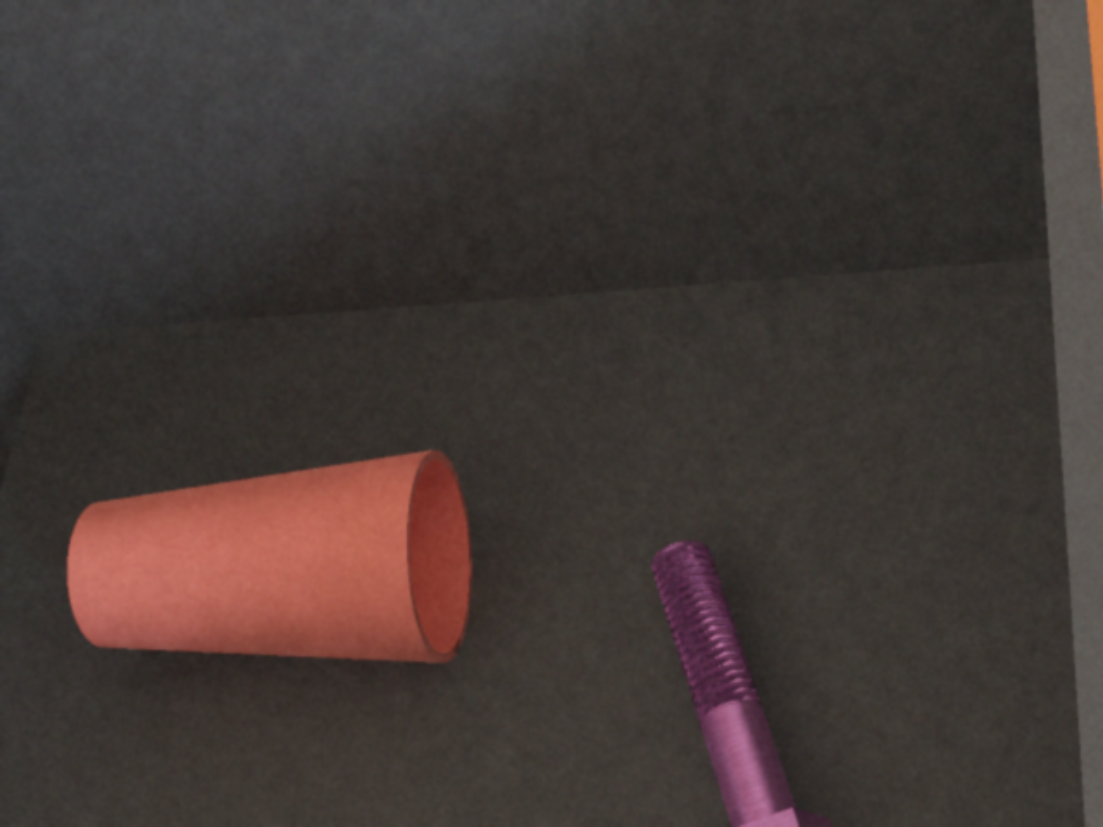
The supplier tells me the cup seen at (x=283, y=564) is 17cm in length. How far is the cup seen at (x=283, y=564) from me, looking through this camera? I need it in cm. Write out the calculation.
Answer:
Real size = 17.0 cm (as stated)
Edges: (69, 556), (471, 556)
Size in the image = 471 - 69 = 402 px
Focal length ≈ 2040 px
Depth = focal length × real size / size in the image = 2040 × 17.0 / 402 = 86.3 cm
